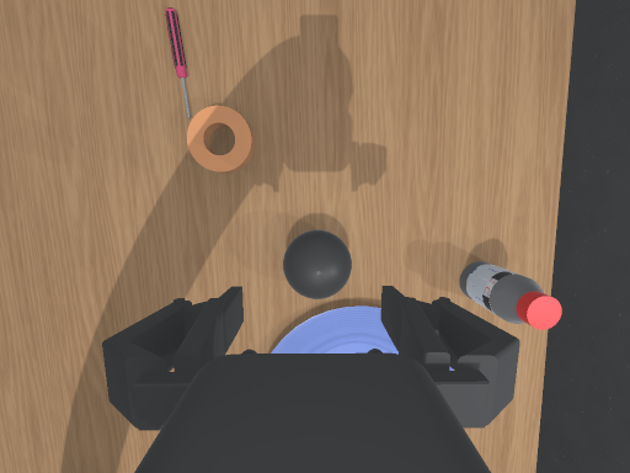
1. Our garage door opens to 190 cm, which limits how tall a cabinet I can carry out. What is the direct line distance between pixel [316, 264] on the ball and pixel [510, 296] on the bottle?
17.8 cm.
